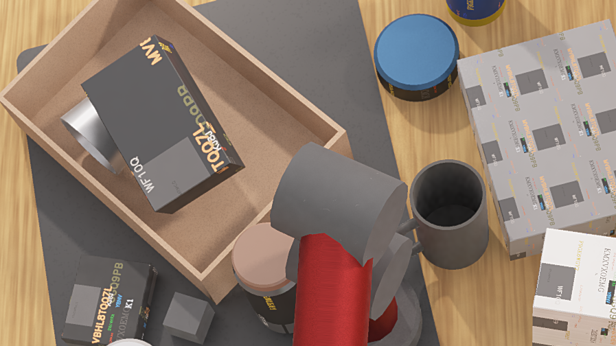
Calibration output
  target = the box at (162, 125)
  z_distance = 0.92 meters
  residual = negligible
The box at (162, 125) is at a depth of 0.92 meters.
